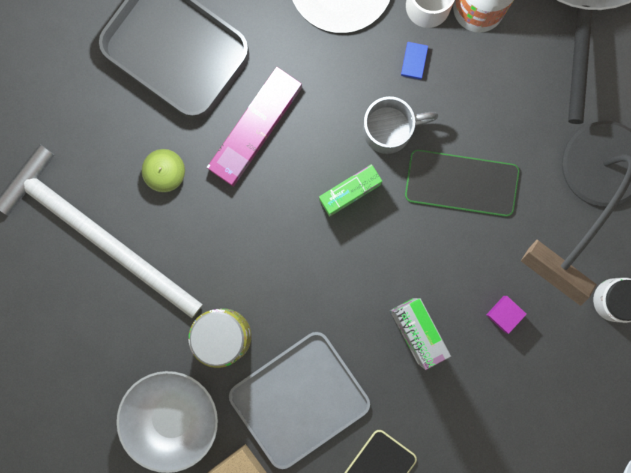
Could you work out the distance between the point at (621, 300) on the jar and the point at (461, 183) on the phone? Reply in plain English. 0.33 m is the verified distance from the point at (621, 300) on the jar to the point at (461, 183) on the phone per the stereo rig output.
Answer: The 3D distance between the point at (621, 300) on the jar and the point at (461, 183) on the phone comes to 0.33 m.
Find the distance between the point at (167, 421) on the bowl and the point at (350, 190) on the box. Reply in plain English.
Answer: The point at (167, 421) on the bowl and the point at (350, 190) on the box are 0.5 m apart.
